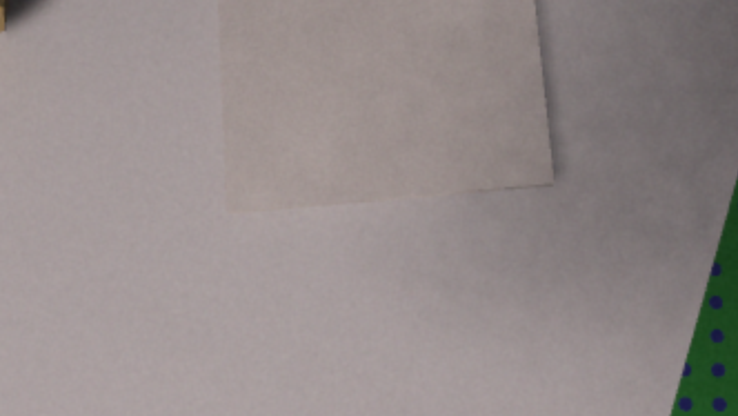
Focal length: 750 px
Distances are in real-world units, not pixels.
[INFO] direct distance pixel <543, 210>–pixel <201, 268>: 105mm
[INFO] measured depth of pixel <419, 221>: 229mm
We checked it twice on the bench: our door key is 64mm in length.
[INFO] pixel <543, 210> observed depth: 225mm
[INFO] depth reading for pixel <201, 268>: 235mm
